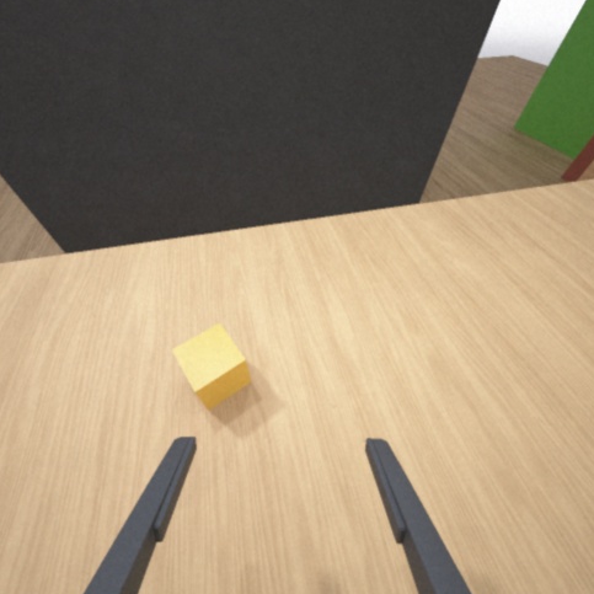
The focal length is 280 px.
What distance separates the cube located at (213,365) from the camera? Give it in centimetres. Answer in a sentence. The depth of the cube located at (213,365) is 16.2 cm.
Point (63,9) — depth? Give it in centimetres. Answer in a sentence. The camera is separated from point (63,9) by 36.9 cm.
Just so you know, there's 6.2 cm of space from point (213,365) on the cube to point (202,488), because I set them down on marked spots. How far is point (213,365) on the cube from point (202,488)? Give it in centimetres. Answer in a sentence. Measured point to point, point (213,365) on the cube and point (202,488) are 6.2 cm apart.
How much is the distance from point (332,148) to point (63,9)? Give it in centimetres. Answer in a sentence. The straight-line distance between point (332,148) and point (63,9) is 43.7 cm.
